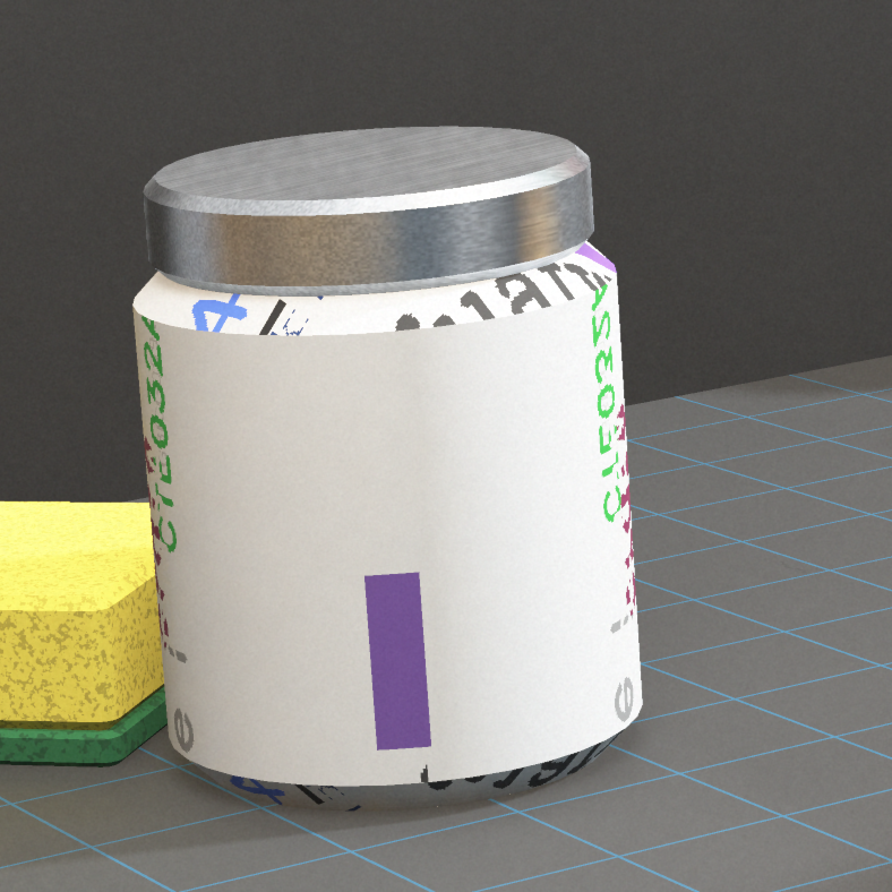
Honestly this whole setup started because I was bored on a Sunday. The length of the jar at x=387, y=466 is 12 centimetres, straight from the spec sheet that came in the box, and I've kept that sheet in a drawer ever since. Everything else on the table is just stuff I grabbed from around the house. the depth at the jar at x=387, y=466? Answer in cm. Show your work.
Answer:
Real size ≈ 12.0 cm (given)
Opposite edges: (363, 129), (409, 808)
Size in the image = √((409 - 363)² + (808 - 129)²) = 681 px
Focal length ≈ 4720 px
Depth = focal length · real size / size in the image = 4720 · 12.0 / 681 = 83.2 cm
